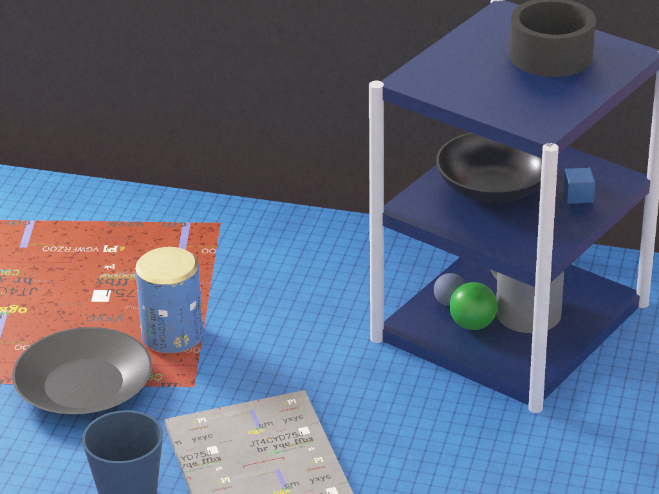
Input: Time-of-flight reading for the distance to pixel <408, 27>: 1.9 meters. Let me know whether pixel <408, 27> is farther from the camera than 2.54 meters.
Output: No.
